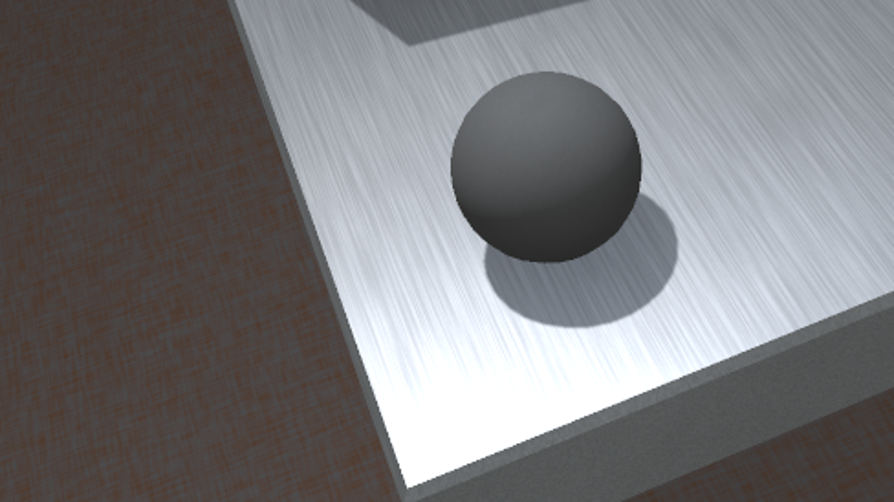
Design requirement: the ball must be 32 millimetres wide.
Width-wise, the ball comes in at 39 millimetres.
